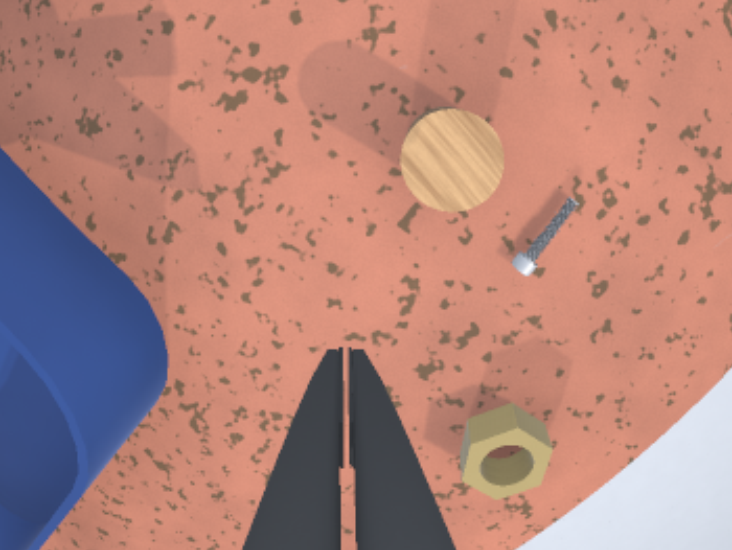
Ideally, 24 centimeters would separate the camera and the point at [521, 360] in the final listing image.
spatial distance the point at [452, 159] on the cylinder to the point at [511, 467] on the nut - 13 centimeters
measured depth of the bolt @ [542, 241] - 16 centimeters
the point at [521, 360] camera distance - 18 centimeters
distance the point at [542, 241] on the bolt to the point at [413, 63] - 7 centimeters
